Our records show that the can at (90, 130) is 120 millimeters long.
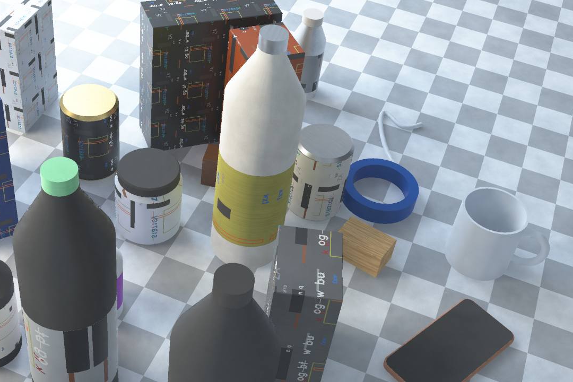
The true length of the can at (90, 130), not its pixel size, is 120 millimeters.
